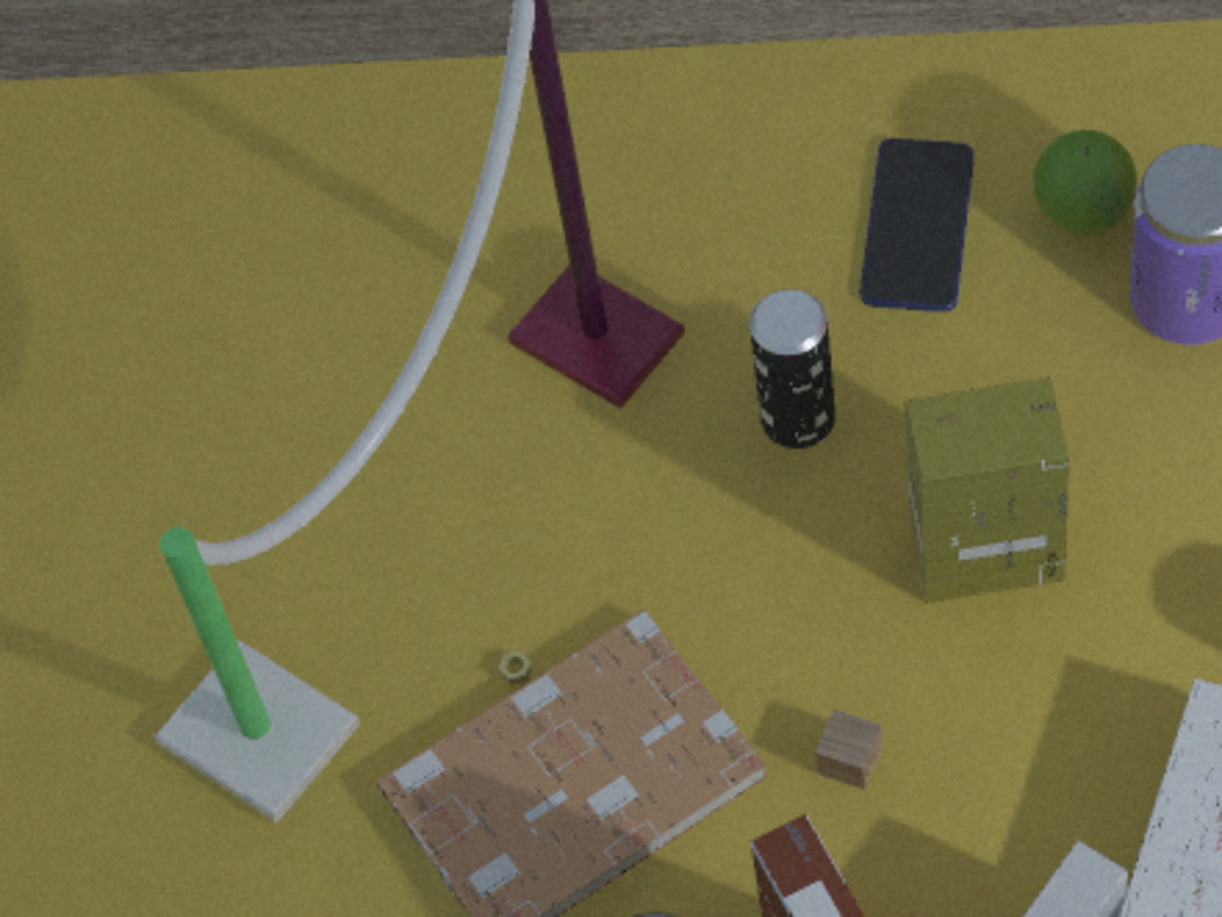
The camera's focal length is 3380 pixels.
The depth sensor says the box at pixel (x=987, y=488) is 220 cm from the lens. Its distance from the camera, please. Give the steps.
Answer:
Depth = 220.0 cm (given)
So the depth is 220.0 cm.
